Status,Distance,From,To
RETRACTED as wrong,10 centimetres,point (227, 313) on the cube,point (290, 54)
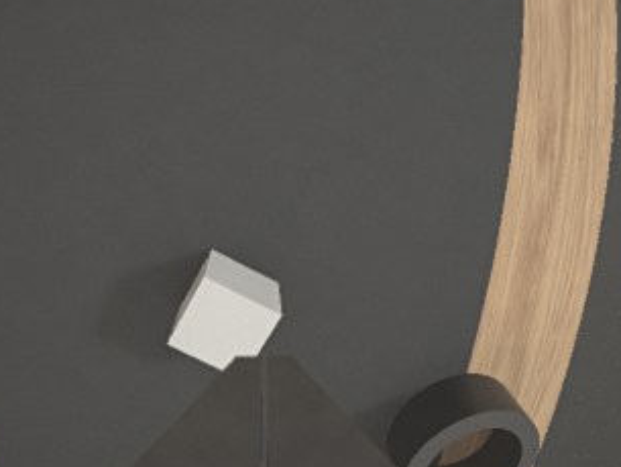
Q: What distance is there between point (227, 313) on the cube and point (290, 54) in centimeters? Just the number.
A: 14.8
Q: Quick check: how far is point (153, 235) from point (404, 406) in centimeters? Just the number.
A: 21.2
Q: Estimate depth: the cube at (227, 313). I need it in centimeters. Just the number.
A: 25.6
